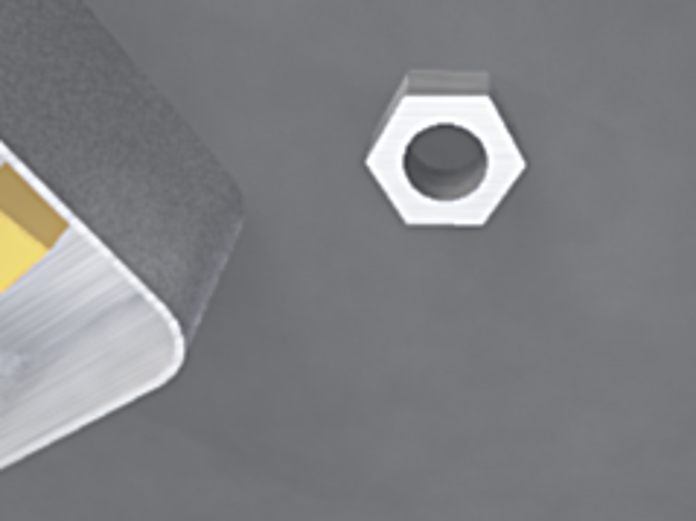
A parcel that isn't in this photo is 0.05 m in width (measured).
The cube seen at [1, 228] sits 0.25 m from the camera.
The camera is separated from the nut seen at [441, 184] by 0.24 m.
